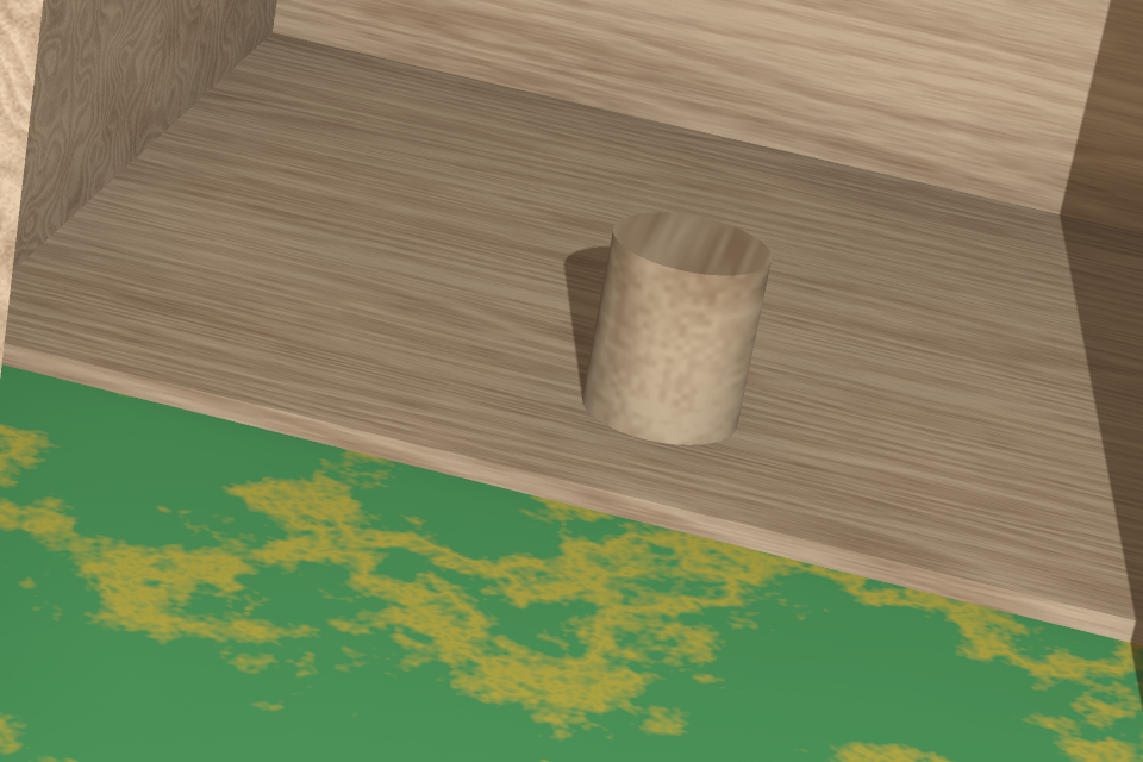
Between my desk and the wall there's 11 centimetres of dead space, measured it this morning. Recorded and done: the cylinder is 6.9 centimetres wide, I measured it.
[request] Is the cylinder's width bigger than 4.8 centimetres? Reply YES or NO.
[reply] YES.
